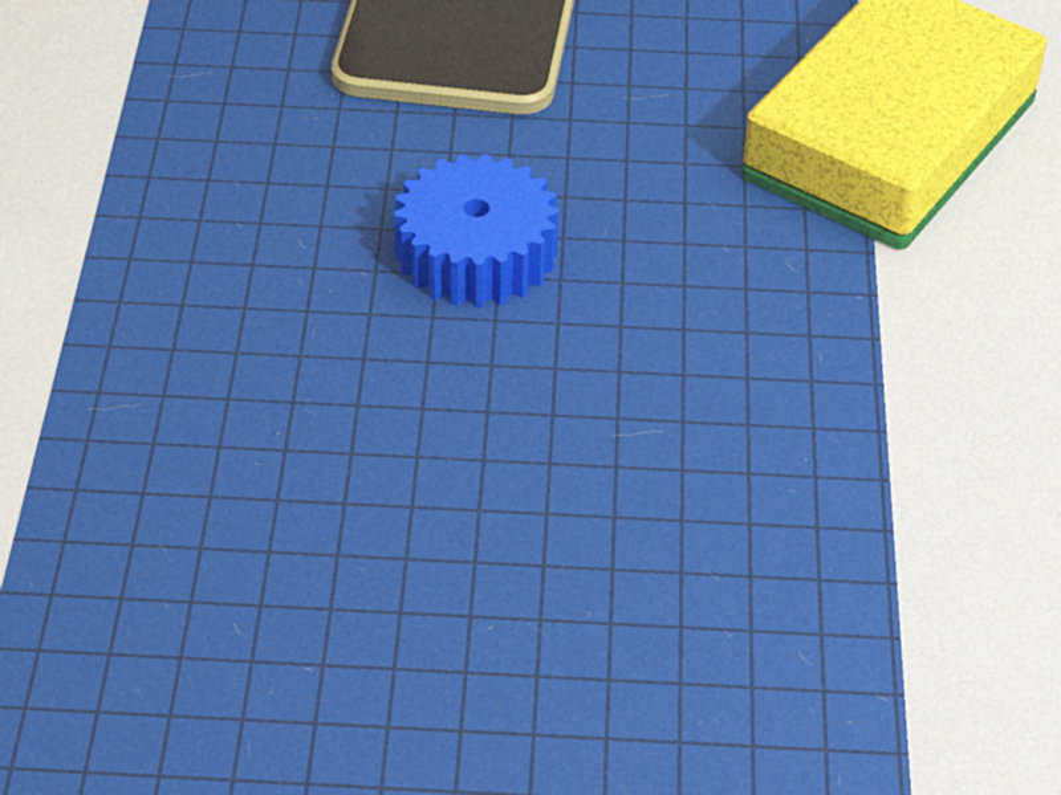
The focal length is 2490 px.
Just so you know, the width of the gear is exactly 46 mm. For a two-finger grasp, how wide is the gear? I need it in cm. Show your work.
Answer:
Physical size ≈ 4.6 cm (your figure)
No estimate is needed, so the answer is 4.6 cm.
